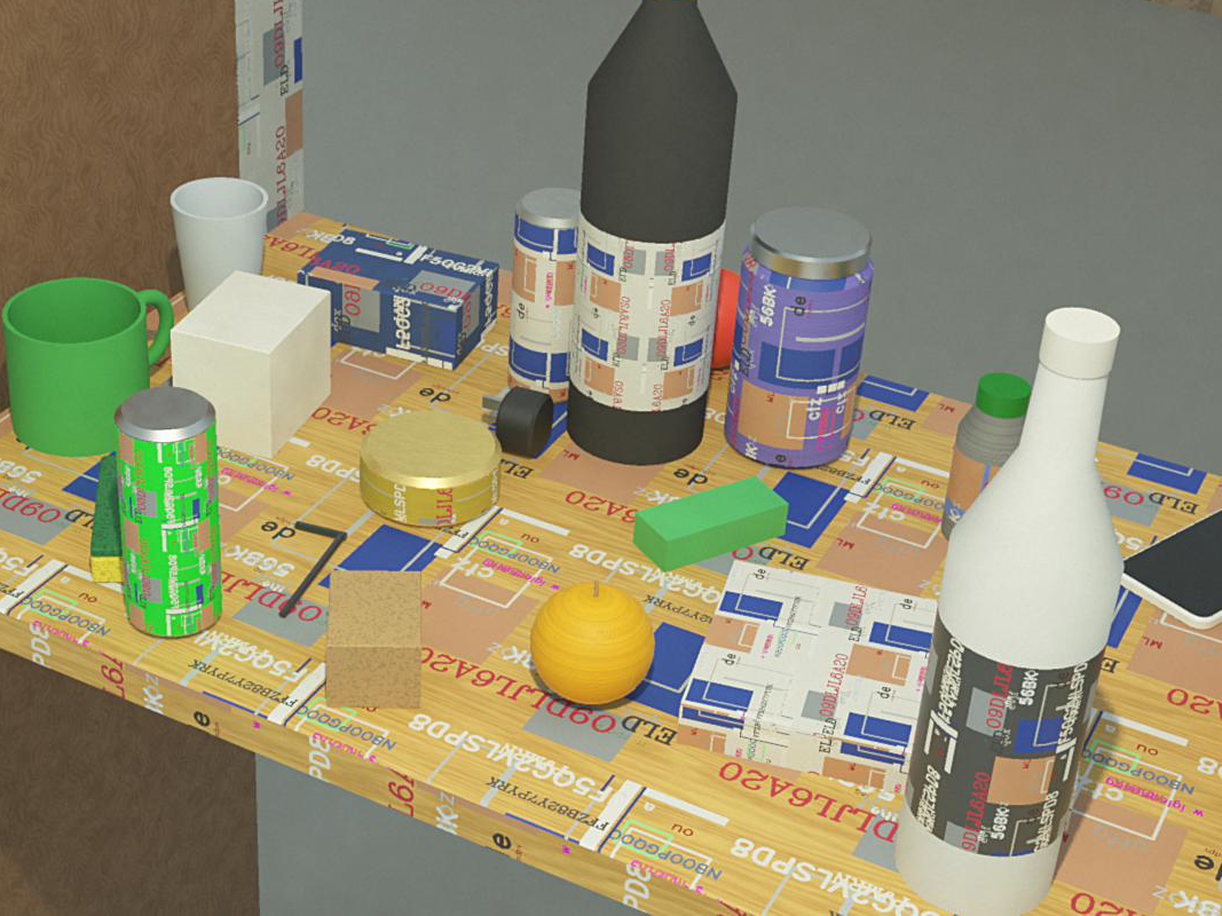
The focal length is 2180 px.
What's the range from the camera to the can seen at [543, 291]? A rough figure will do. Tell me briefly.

I'd say 137 centimeters.

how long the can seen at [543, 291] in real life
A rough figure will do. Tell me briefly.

13 centimeters end to end.

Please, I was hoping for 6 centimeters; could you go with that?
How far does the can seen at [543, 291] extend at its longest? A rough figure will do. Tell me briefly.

close to 13 centimeters

